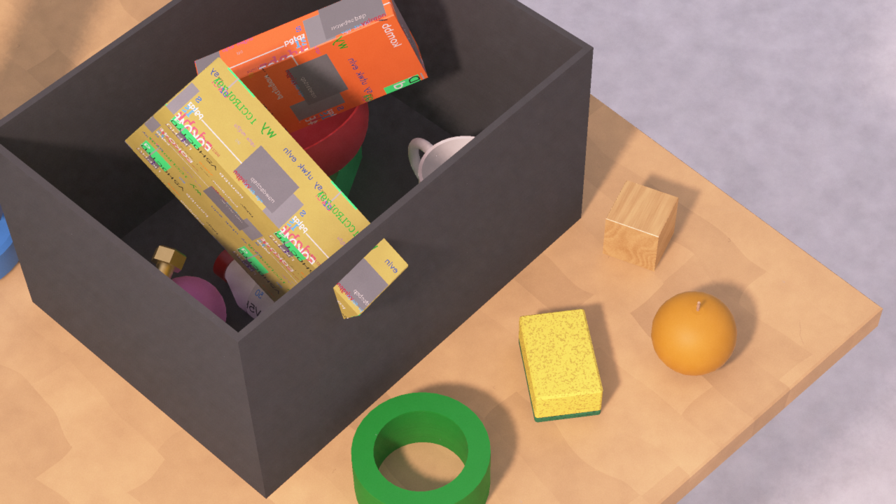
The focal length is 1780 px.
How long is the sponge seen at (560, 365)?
Estimated 0.09 m.

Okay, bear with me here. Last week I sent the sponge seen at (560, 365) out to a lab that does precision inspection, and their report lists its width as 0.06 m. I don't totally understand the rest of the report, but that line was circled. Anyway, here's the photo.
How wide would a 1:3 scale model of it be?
Going by the figure you gave, it's 0.02 m.

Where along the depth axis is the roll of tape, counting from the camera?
That's 1.46 m.

